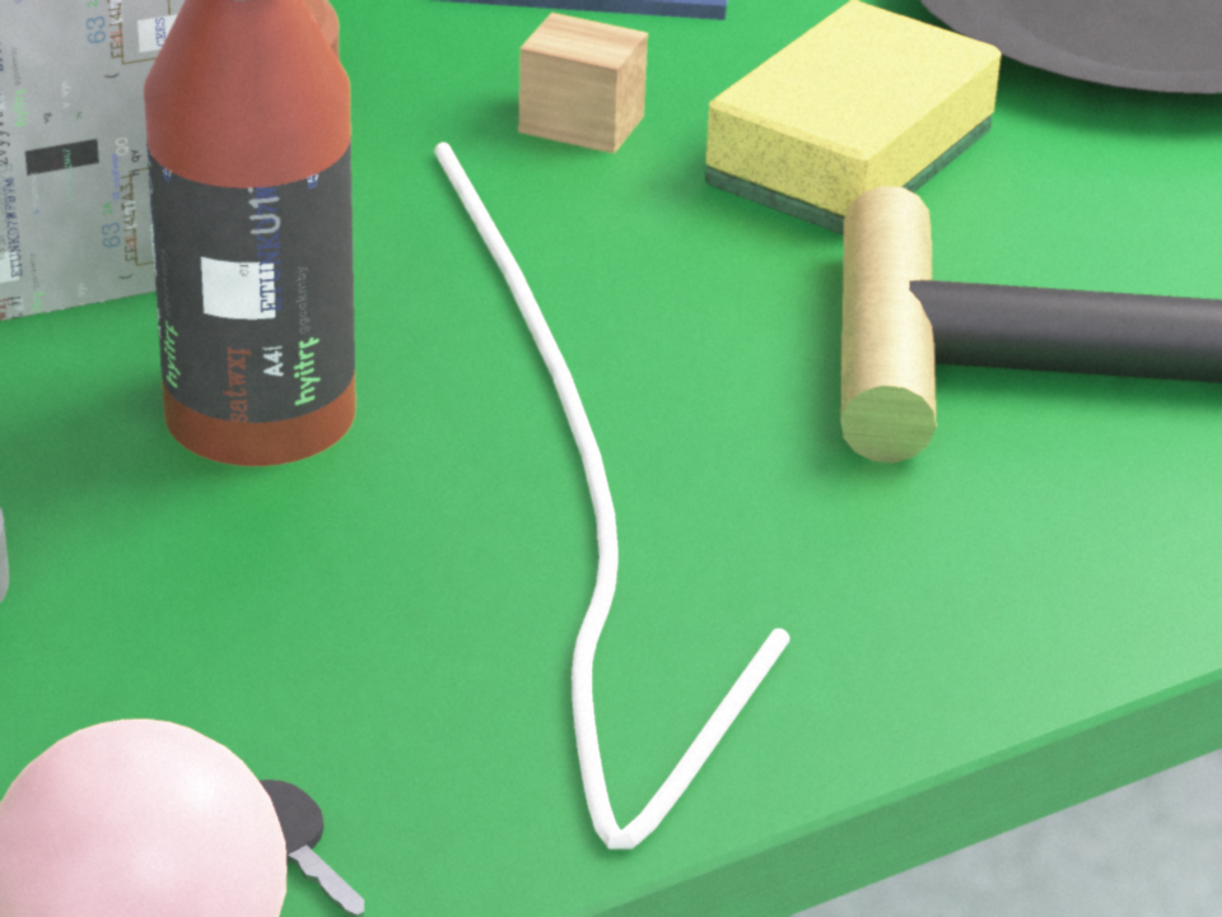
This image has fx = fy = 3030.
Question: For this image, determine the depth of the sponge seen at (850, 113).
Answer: 96.7 cm

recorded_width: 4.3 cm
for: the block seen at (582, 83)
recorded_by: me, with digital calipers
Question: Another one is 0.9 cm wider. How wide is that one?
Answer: 5.2 cm

